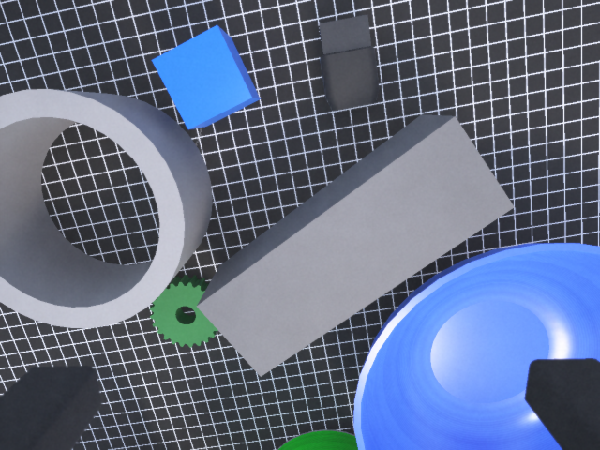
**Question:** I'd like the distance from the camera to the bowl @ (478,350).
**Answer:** Roughly 8.7 inches from the viewpoint.

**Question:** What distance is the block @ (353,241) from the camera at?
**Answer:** The depth is 6.4 inches.

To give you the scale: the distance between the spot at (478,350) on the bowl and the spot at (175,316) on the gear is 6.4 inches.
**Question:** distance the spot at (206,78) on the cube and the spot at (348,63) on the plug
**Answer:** Straight line: 2.4 inches.

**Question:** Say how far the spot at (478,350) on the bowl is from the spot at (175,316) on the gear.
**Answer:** 6.4 inches

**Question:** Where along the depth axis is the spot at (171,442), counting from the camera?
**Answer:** The camera is 9.8 inches from the spot at (171,442).

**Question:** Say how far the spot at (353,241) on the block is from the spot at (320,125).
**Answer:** 2.5 inches

